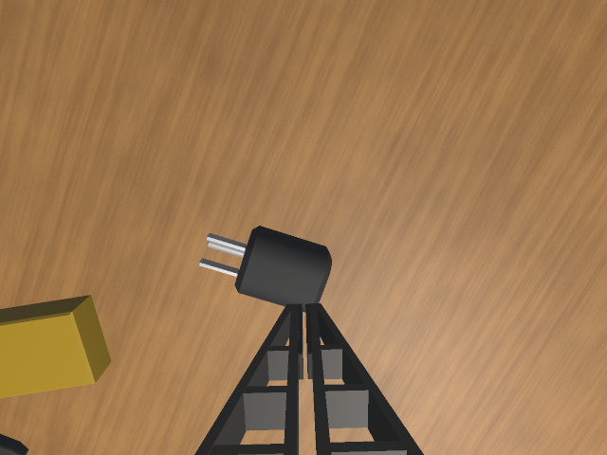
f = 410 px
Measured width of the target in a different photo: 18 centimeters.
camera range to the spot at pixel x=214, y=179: 19.8 centimeters.
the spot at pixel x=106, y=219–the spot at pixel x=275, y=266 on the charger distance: 8.8 centimeters.
